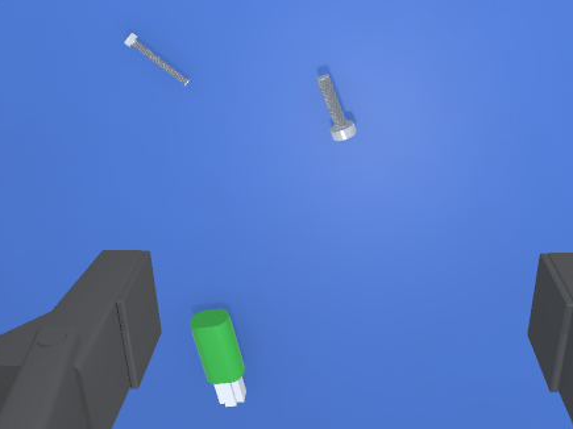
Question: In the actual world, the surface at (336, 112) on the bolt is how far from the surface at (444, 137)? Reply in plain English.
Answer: 4.4 cm or so.

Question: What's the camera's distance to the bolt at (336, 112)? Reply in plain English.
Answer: About 23.1 cm.

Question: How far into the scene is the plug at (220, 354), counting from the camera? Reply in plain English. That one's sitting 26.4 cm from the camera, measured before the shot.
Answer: That's 26.4 cm.

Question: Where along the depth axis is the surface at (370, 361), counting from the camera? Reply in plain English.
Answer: The camera is 27.4 cm from the surface at (370, 361).

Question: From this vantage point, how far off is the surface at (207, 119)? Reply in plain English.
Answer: 22.5 cm.

